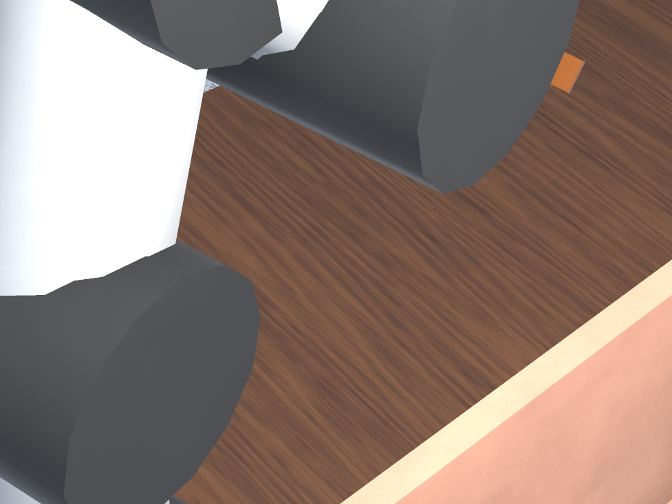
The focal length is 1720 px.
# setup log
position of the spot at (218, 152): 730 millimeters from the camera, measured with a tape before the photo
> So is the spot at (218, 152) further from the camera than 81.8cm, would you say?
no
